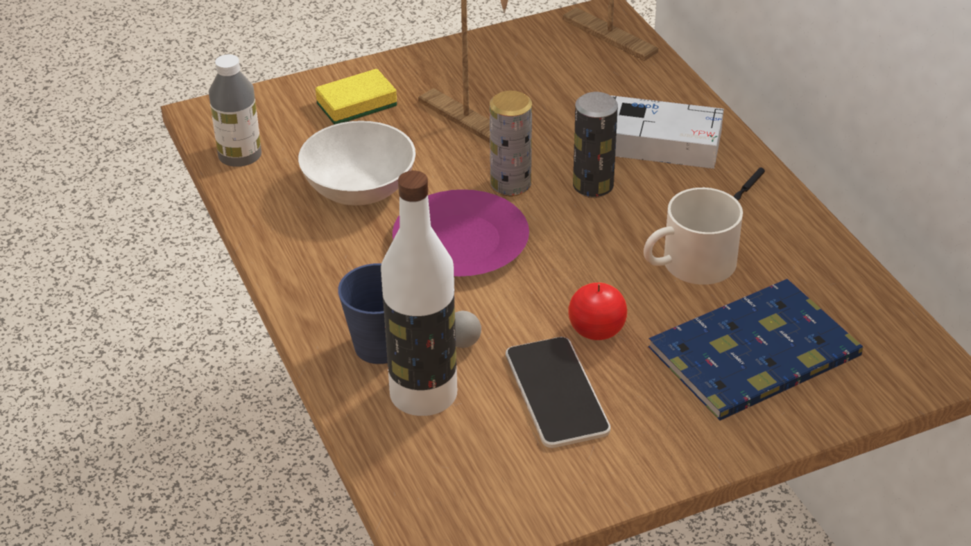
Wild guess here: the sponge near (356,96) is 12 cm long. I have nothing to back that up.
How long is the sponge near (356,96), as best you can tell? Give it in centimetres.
Around 10 cm long.
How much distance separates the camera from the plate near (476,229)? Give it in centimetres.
The depth is 202 cm.
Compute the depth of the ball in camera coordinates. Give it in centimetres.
Approximately 184 cm.
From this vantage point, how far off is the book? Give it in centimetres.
Depth: 184 cm.
